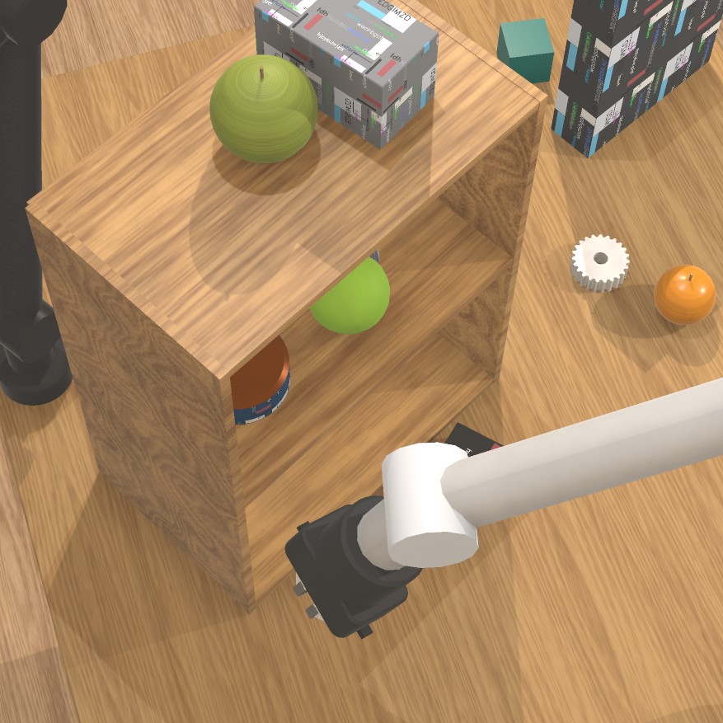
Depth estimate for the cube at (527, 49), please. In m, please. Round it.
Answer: 1.77 metres
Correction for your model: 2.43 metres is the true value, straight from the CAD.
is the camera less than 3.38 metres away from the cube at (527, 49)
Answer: yes
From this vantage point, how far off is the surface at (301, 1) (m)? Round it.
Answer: 1.64 metres
